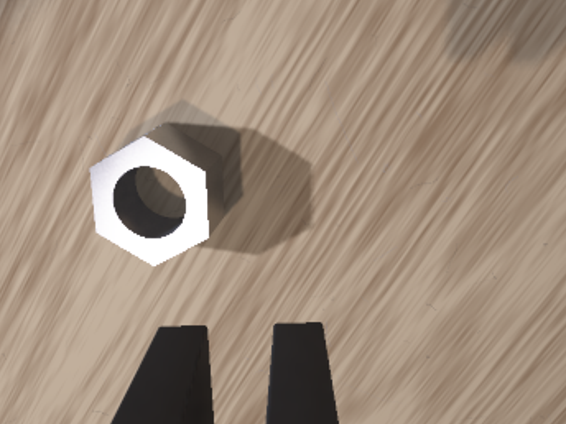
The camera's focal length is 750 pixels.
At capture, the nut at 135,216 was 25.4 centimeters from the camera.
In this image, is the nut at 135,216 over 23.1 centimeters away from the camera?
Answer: yes
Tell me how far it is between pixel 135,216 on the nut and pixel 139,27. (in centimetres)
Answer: 6.2 centimeters
